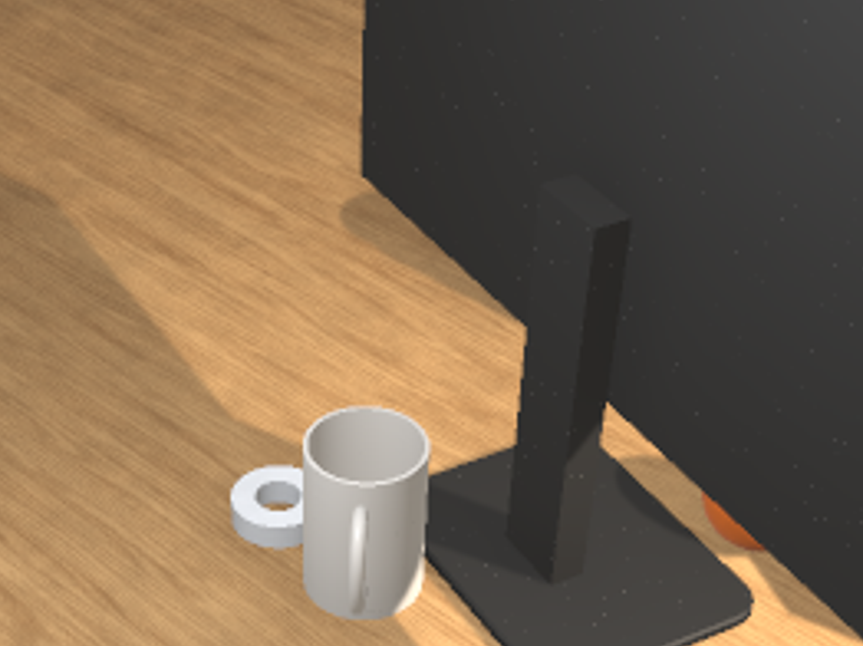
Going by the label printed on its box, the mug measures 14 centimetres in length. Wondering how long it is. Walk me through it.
Real span = 14.0 cm (from the question)
There's nothing to calculate: the length is 14.0 cm.
